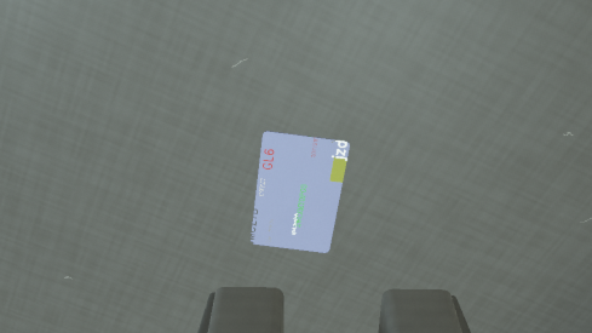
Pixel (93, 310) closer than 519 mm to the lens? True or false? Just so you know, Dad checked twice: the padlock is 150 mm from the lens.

true

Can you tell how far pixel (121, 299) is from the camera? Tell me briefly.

About 438 mm.

